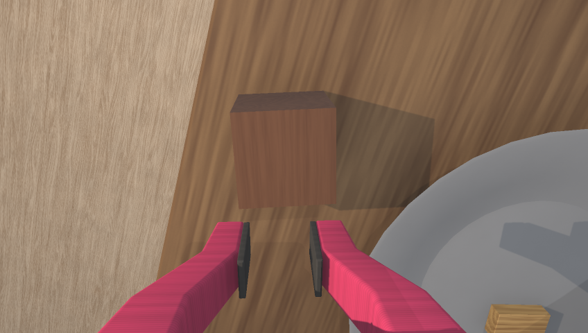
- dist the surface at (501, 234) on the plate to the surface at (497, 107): 0.08 m
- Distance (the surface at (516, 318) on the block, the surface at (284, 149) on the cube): 0.2 m
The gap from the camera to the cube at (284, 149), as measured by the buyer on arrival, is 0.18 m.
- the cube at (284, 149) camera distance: 0.18 m
